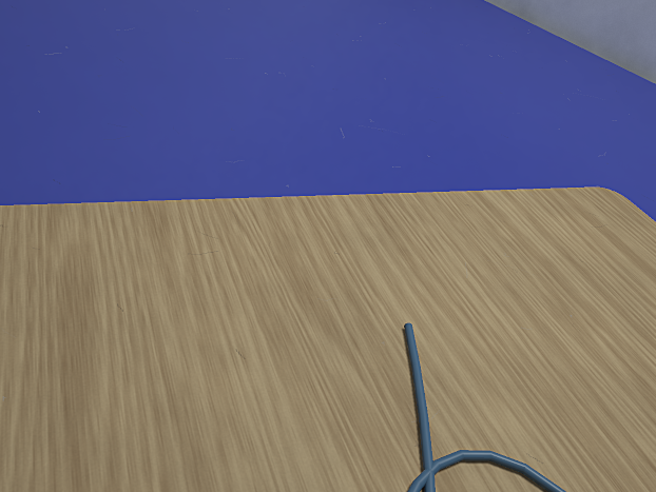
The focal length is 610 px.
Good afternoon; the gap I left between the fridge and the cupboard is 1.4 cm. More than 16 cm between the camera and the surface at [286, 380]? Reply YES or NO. YES
